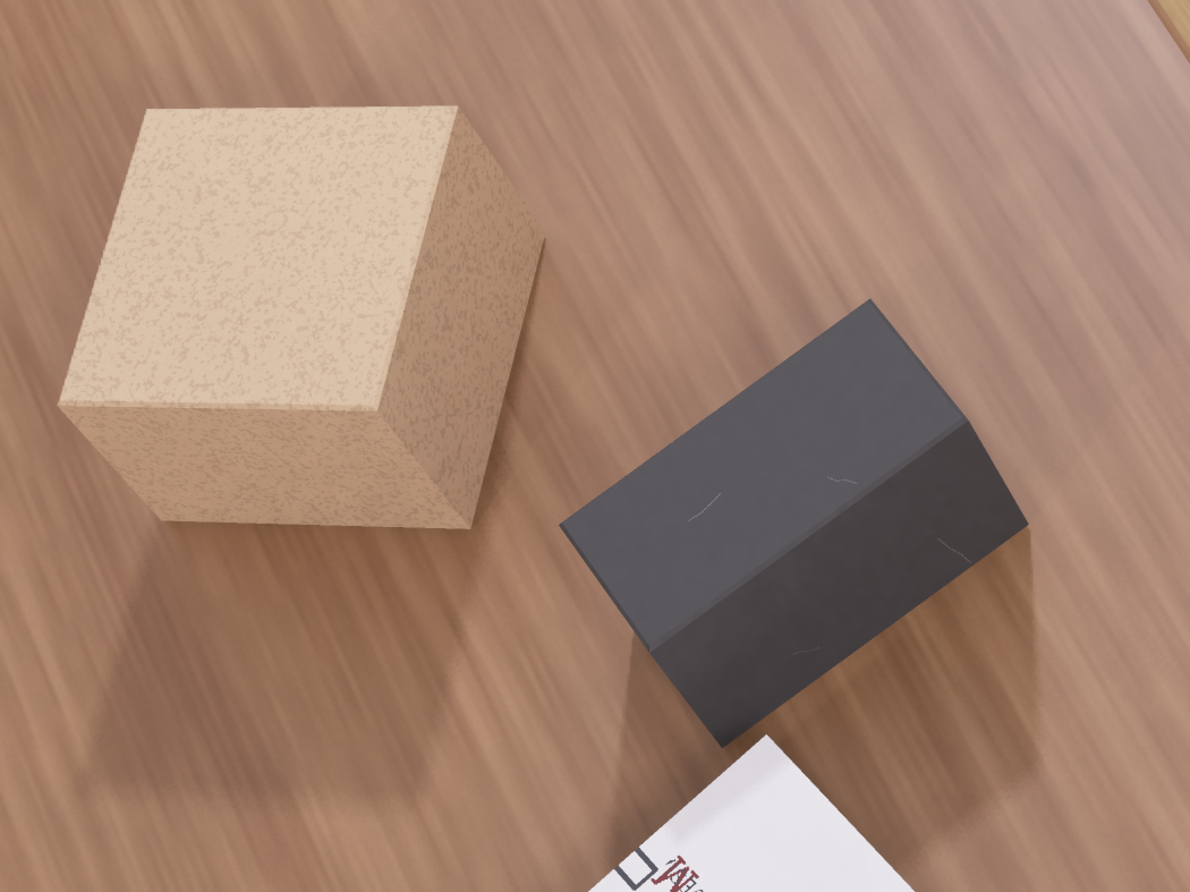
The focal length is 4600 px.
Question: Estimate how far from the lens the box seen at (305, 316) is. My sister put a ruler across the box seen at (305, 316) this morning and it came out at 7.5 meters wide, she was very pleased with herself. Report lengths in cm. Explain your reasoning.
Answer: 7.5 meters can't be right, so I'll go by the picture.
Real size: about 9.1 cm
Opposite edges: (86, 307), (523, 319)
Size in the image = sqrt((523 - 86)^2 + (319 - 307)^2) = 437 px
Distance from the camera = focal length * real size / size in the image = 4600 * 9.1 / 437 = 95.8 cm
